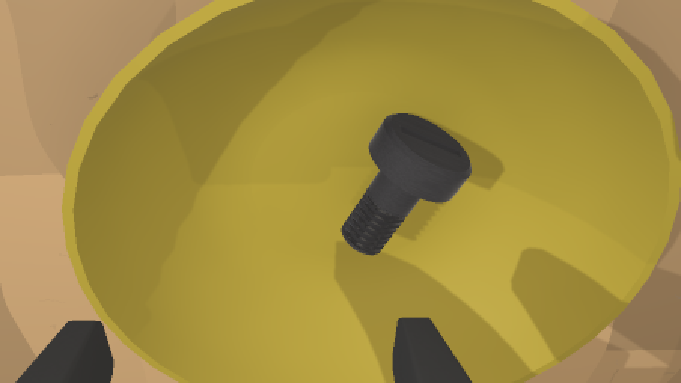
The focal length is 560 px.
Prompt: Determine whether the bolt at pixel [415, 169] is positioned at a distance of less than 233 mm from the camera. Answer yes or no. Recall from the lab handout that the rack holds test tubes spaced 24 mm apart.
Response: Yes

